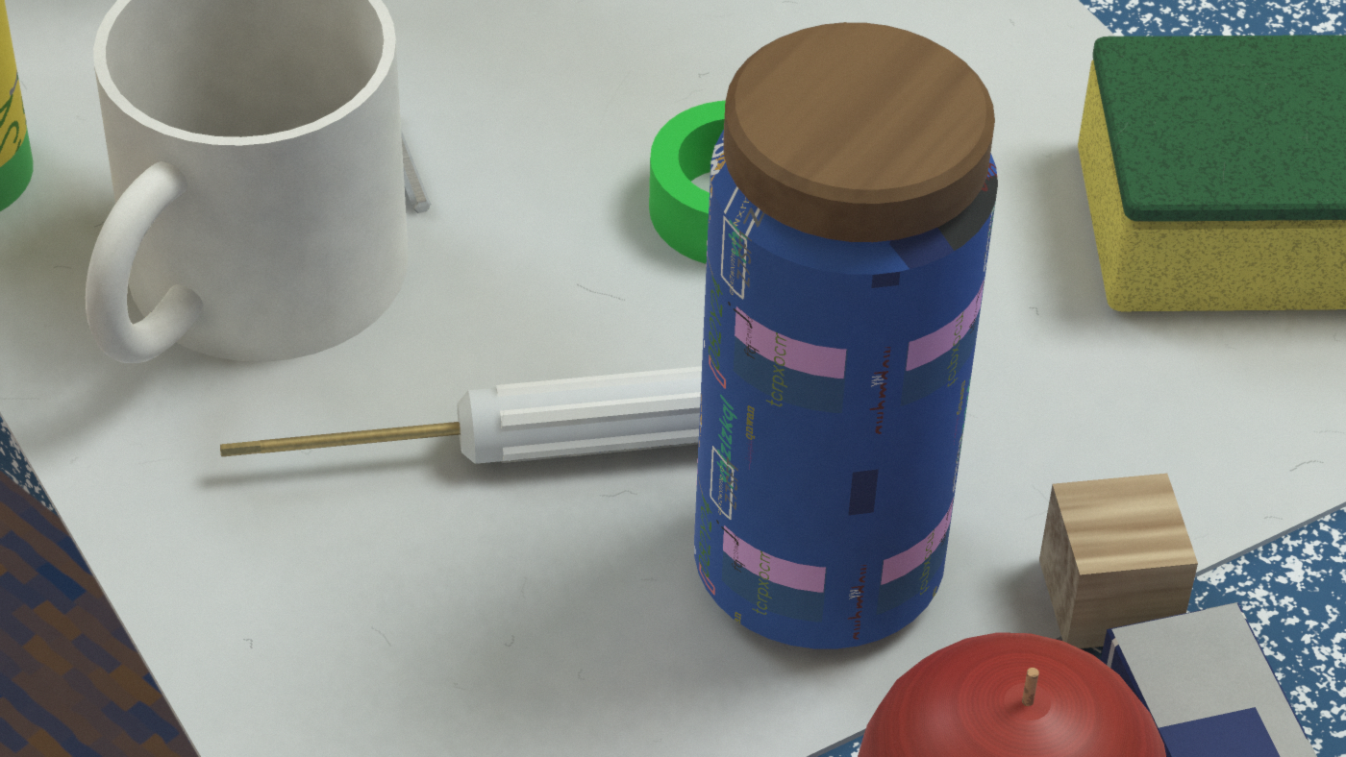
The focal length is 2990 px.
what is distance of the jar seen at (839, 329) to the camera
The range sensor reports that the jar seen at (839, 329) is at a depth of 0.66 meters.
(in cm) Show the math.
Distance = 66.0 cm (as stated)
Answer: 66.0 cm
